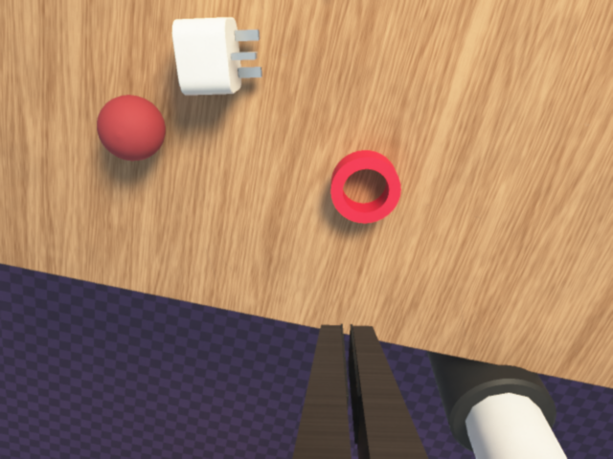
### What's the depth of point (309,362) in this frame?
47.7 in

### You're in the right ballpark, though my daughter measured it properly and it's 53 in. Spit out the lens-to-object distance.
53 in

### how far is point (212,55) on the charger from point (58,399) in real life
58.6 in

